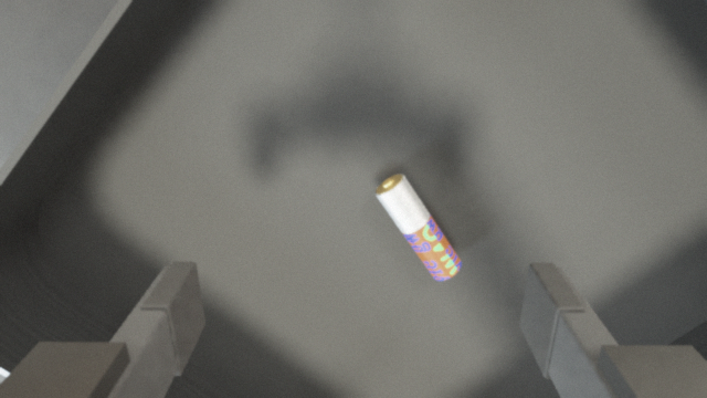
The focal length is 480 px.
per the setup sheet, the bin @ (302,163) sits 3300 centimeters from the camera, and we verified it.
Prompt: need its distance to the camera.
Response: Roughly 20.3 centimeters. The 3300 centimeters figure must have the wrong number or unit.

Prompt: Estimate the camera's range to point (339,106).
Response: 19.3 centimeters

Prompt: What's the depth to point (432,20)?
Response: 17.9 centimeters

